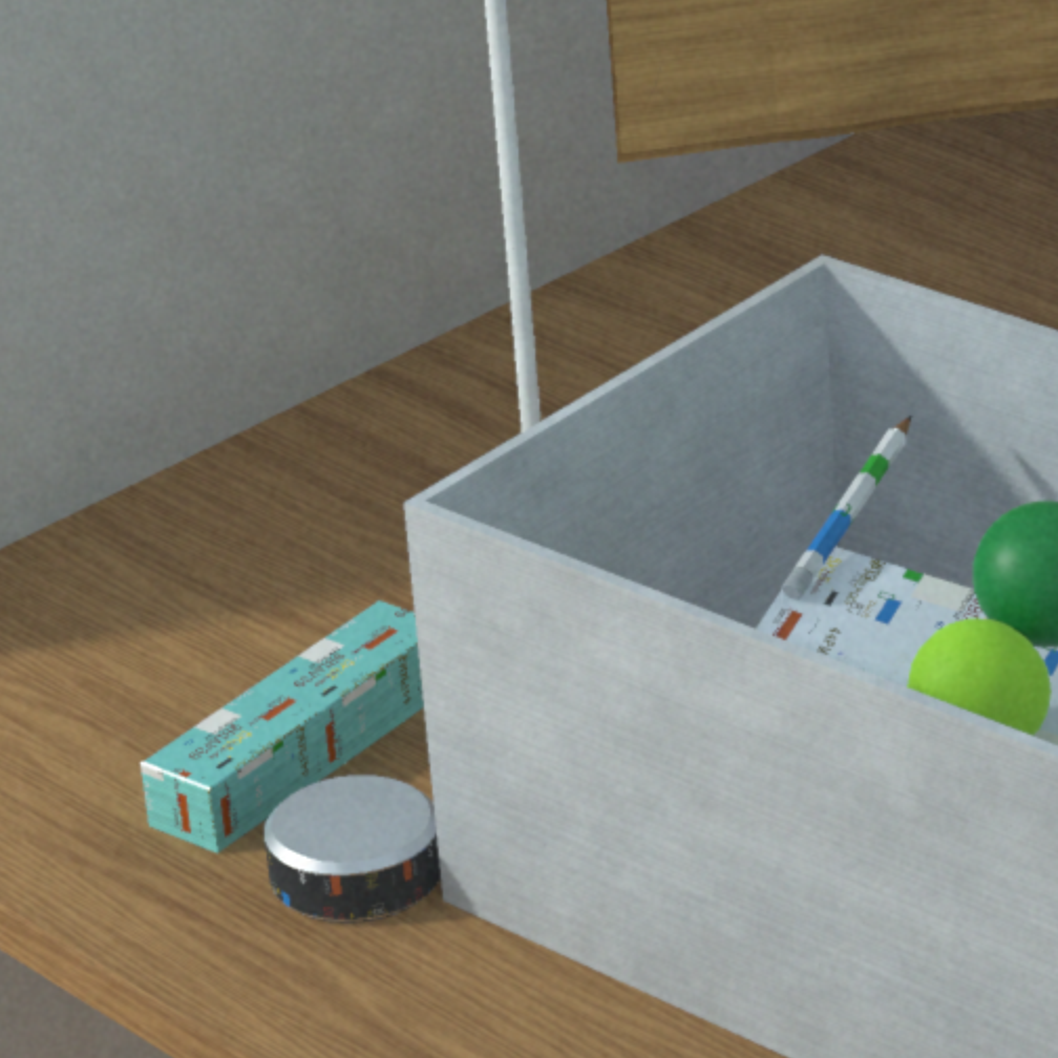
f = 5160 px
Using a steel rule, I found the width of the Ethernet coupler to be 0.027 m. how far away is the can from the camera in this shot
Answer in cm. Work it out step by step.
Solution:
Real span ~ 8.1 cm
Edges: (266, 859), (435, 840)
Apparent span = sqrt((435 - 266)**2 + (859 - 840)**2) = 170 px
Depth = focal length * real span / apparent span = 5160 * 8.1 / 170 = 245.9 cm
